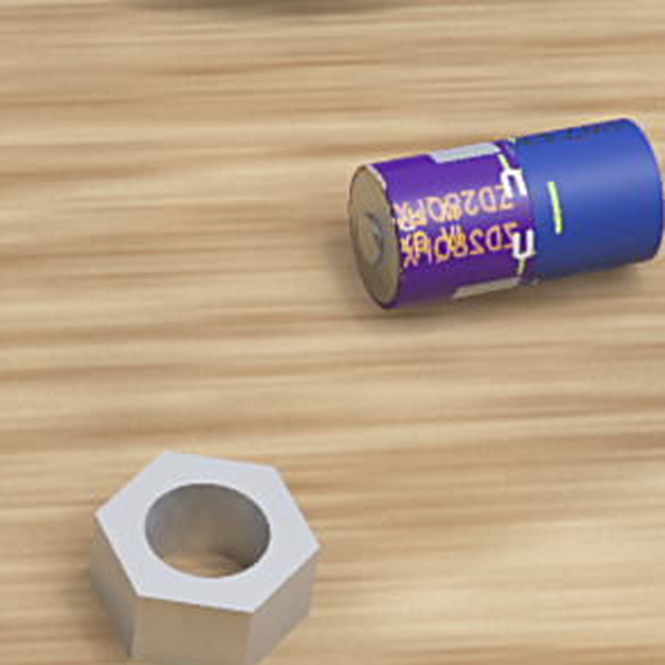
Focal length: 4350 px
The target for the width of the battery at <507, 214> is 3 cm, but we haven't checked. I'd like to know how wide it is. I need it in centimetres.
2.5
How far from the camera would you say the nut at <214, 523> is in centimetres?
72.3
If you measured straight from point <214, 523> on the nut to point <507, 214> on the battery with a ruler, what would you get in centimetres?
8.1
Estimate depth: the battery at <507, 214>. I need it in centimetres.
75.5
